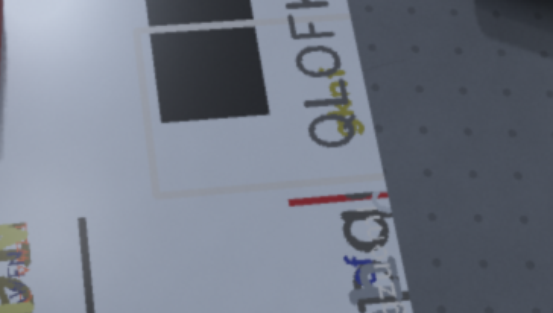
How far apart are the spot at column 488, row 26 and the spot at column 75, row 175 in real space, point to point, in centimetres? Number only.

11.8

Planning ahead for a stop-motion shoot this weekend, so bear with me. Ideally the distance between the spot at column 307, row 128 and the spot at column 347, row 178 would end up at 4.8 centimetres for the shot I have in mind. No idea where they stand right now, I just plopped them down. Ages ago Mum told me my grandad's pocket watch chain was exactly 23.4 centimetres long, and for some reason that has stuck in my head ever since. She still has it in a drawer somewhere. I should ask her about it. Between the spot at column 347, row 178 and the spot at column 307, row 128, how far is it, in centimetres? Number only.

1.6

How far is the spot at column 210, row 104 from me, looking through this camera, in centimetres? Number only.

25.8

